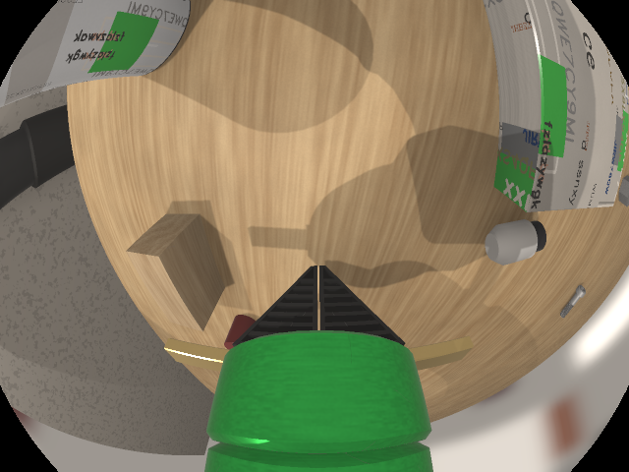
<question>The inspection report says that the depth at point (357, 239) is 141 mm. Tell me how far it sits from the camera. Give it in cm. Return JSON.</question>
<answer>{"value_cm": 14.1}</answer>
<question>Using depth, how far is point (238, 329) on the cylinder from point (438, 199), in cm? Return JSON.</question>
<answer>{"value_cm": 20.5}</answer>
